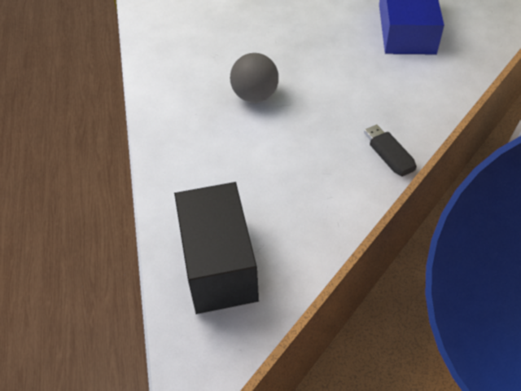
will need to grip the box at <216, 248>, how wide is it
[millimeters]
41mm.
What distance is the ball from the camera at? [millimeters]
468mm.
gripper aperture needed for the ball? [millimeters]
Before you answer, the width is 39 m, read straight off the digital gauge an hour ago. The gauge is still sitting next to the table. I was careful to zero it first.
Roughly 39mm. The 39 m figure must have the wrong number or unit.
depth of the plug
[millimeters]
448mm.
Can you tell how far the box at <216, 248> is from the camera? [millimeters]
359mm.
